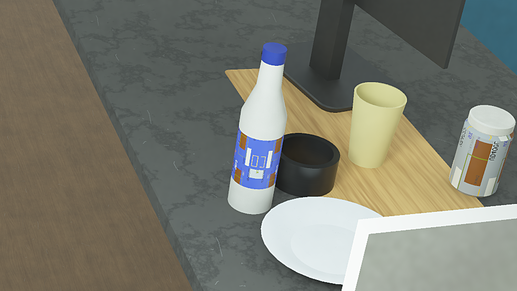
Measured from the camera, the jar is 5 ft away.
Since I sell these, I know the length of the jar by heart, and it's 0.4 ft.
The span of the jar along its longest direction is 0.4 ft.
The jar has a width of 0.2 ft.
